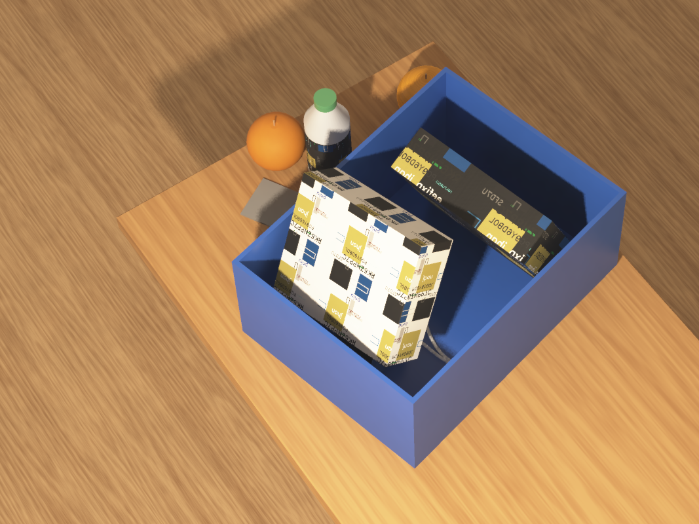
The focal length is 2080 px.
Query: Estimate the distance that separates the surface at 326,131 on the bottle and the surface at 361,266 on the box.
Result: 0.28 metres
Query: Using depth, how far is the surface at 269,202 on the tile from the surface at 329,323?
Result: 0.3 metres
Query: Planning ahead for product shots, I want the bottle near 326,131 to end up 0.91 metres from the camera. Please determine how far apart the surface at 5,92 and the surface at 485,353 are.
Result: 1.53 metres
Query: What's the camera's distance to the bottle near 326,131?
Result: 2.73 metres
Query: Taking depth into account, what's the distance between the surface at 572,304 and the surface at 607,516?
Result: 0.3 metres
